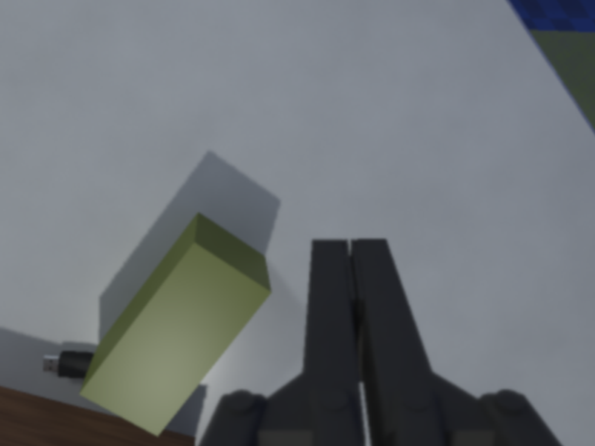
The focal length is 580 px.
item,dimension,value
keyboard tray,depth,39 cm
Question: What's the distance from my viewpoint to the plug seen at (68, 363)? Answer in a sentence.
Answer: Seen from the camera, the plug seen at (68, 363) lies at a depth of 26.9 cm.

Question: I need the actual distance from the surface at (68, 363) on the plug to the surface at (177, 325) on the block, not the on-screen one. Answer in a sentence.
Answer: The surface at (68, 363) on the plug and the surface at (177, 325) on the block are 6.8 cm apart.

